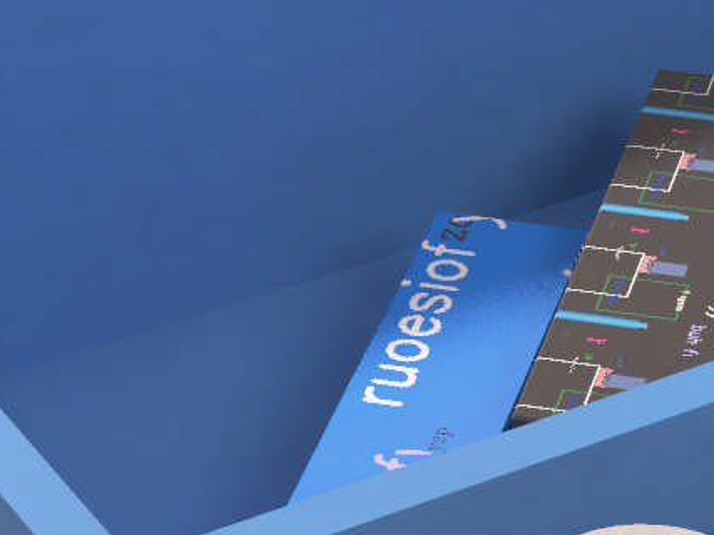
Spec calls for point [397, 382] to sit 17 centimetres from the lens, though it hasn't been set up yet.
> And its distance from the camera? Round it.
84 centimetres.
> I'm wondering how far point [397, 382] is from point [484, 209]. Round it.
14 centimetres.
